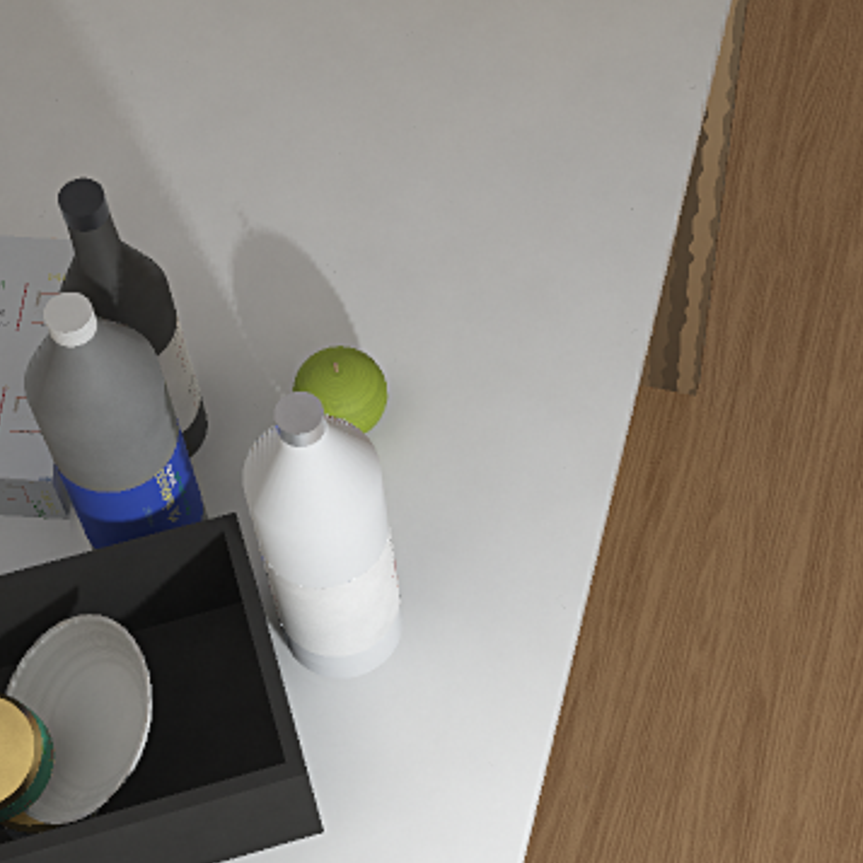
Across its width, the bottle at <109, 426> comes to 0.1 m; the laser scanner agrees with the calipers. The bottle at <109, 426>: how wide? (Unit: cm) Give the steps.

True size ≈ 10.0 cm, as given
No estimate is needed, so the answer is 10.0 cm.
